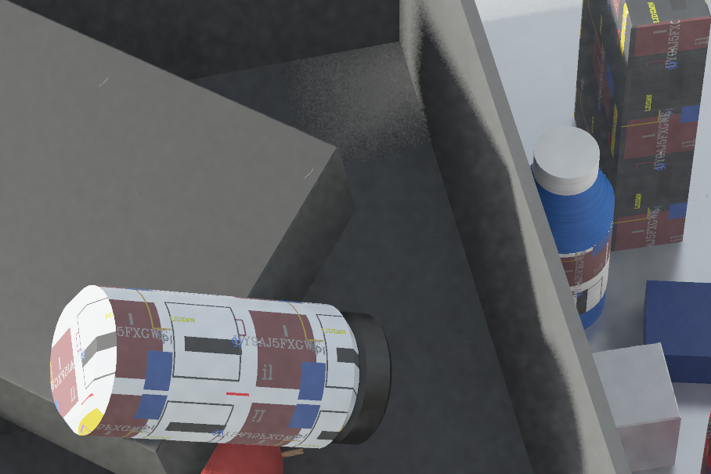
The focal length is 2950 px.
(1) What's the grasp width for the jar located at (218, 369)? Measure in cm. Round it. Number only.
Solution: 6
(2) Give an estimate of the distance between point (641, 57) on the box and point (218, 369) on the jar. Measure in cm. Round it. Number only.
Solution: 26
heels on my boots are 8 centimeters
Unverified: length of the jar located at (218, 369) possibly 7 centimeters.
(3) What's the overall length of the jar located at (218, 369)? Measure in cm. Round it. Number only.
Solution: 14
